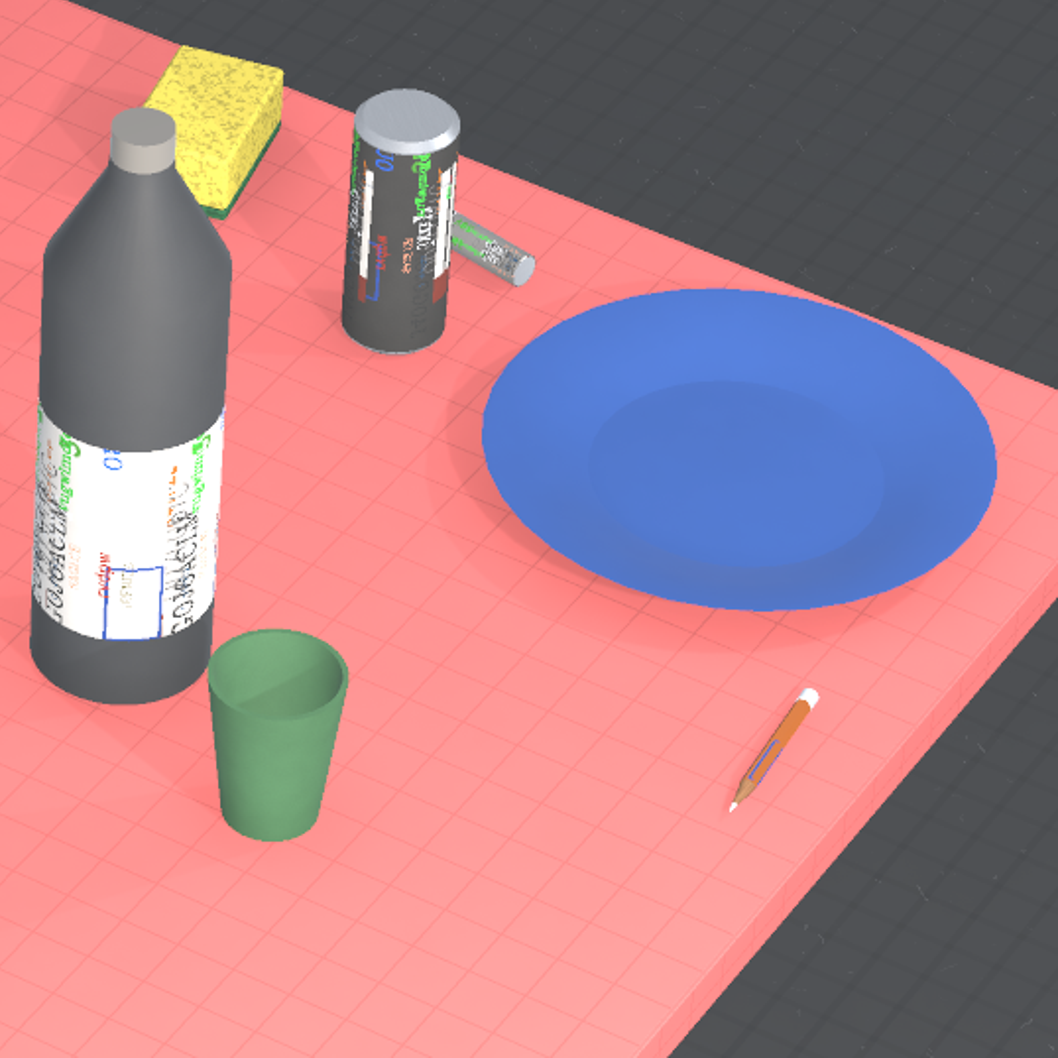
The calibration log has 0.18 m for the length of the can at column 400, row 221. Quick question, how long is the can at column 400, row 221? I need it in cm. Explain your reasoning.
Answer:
Real span = 18.0 cm (your figure)
Answer: 18.0 cm
